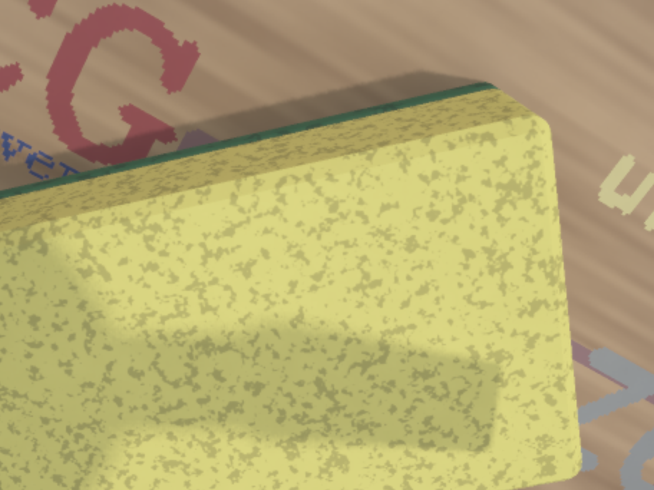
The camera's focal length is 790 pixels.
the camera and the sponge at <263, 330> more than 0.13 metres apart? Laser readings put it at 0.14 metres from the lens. Yes
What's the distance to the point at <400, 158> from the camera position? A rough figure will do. Depth: 0.13 metres.
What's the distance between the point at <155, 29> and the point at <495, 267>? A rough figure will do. 0.08 metres
